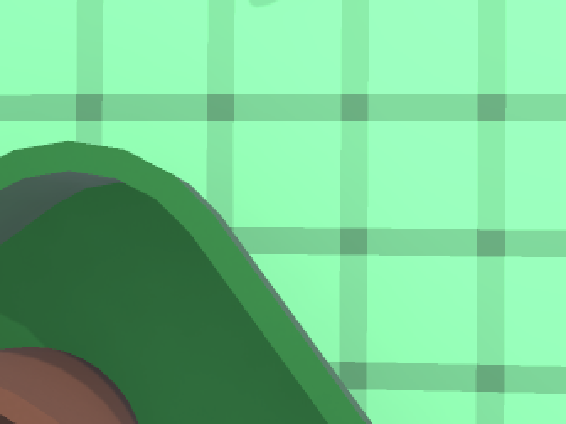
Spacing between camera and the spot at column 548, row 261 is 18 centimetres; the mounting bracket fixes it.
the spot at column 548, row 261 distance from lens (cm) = 18
